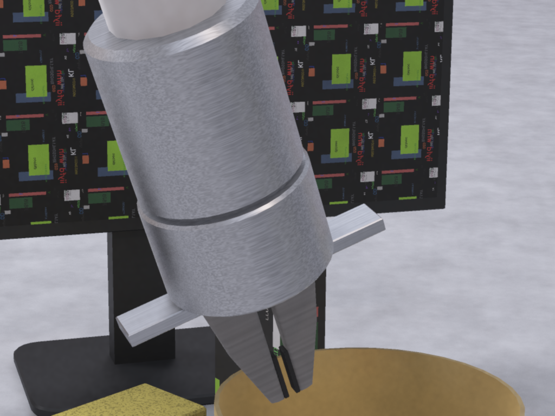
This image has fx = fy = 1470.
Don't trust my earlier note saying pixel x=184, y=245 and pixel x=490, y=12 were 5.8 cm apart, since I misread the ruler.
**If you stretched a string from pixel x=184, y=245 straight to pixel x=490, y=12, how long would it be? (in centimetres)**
Approximately 338.8 cm.

